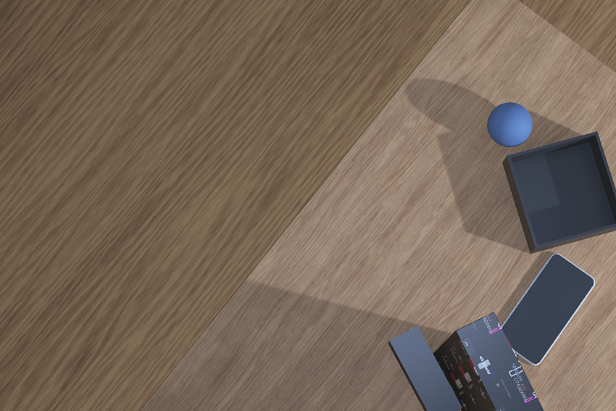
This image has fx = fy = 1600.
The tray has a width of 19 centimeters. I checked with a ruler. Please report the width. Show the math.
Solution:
True size = 19.0 cm (given)
There's nothing to calculate: the width is 19.0 cm.
